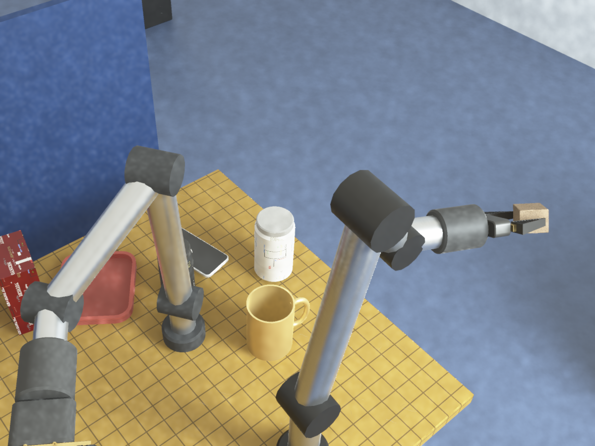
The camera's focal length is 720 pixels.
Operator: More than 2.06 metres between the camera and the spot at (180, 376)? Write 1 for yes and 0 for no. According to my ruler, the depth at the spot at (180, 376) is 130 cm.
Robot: 0
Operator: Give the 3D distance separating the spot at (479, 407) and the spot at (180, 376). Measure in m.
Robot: around 1.04 metres
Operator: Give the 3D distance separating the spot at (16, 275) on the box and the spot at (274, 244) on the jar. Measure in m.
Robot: around 0.46 metres
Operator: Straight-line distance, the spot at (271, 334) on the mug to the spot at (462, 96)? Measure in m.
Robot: around 2.07 metres
